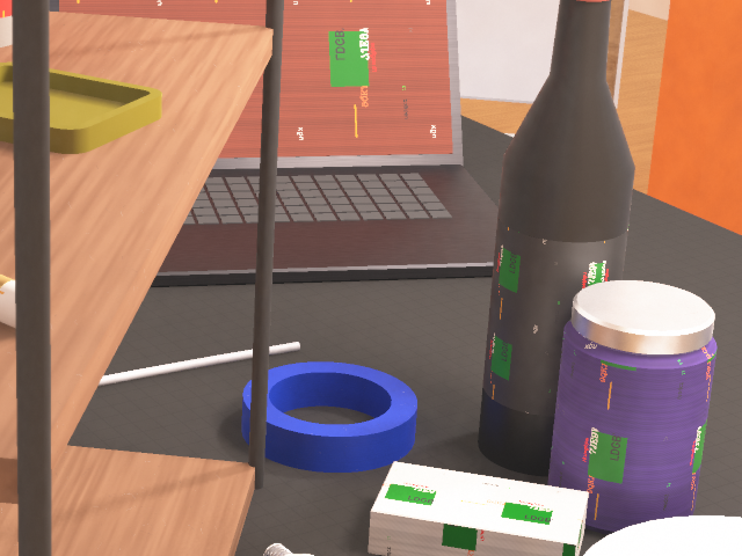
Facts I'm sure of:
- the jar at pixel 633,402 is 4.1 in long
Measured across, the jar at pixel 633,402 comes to 2.4 in.
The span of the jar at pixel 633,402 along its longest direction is 4.1 in.
